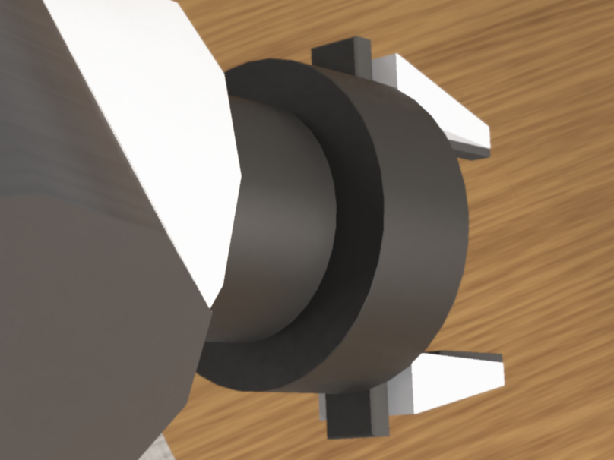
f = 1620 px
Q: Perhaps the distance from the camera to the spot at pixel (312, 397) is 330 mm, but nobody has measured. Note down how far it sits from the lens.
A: 1711 mm
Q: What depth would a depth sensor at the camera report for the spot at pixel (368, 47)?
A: 365 mm
